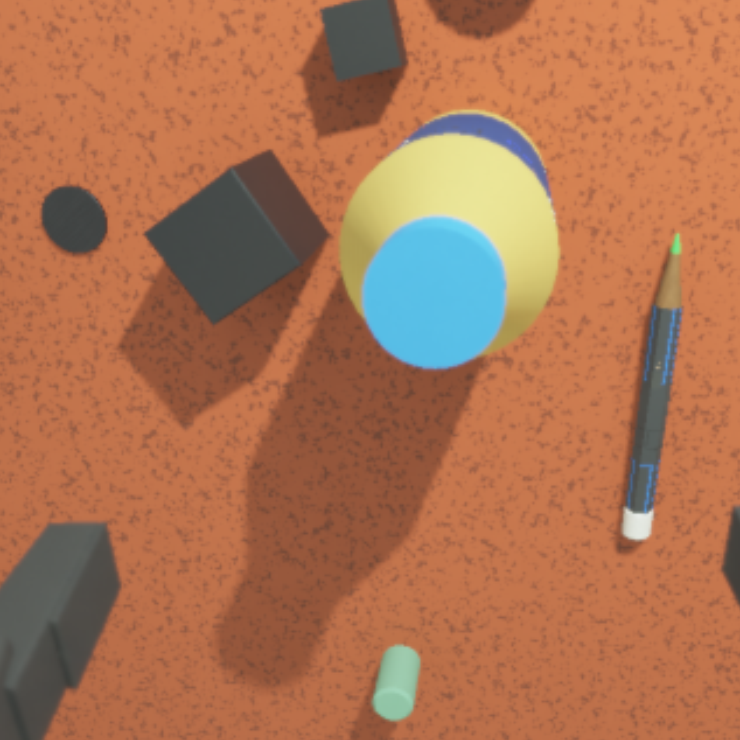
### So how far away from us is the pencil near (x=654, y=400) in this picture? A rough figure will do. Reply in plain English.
Measured from the camera, the pencil near (x=654, y=400) is 0.32 m away.

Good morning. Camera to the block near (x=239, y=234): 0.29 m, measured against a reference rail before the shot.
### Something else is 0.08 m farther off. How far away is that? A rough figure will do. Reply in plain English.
It works out to 0.37 m.

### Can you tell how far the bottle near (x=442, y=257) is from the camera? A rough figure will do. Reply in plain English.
Along the camera's viewing axis, the bottle near (x=442, y=257) is 0.19 m out.

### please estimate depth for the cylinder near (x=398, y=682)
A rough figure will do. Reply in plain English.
The cylinder near (x=398, y=682) is at a depth of 0.37 m.

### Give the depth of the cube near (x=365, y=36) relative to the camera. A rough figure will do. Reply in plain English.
Relative to the camera, the cube near (x=365, y=36) sits at a depth of 0.29 m.

